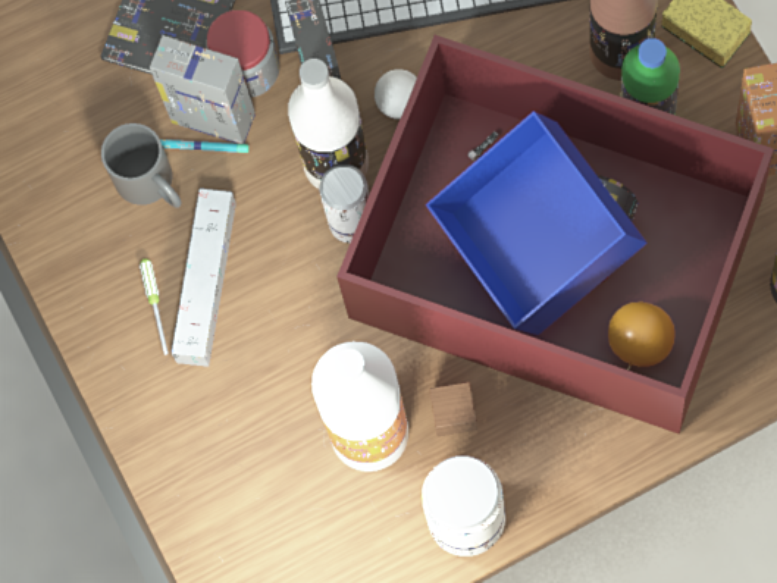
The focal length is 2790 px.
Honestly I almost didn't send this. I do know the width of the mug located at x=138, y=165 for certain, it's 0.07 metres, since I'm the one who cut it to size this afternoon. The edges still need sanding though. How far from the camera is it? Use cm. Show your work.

Actual span = 7.0 cm (given)
Edges: (112, 182), (166, 158)
Span in pixels = sqrt((166 - 112)**2 + (182 - 158)**2) = 59 px
Depth = focal length * actual span / span in pixels = 2790 * 7.0 / 59 = 331.0 cm
